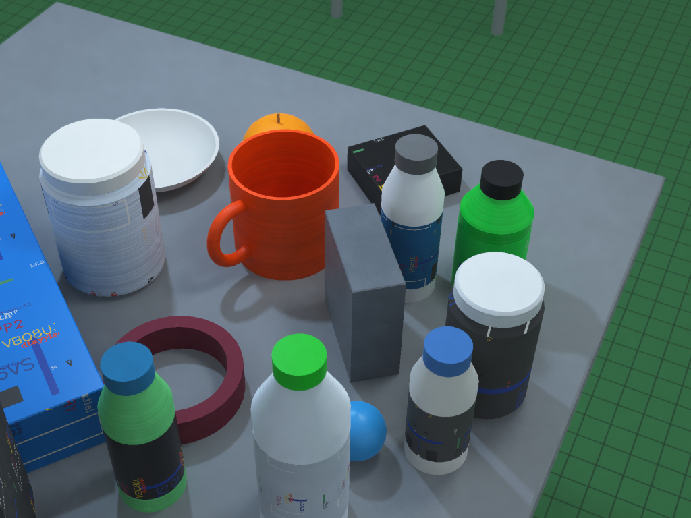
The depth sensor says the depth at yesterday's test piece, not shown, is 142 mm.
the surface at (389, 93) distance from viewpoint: 2201 mm
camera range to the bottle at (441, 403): 632 mm
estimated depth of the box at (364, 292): 676 mm
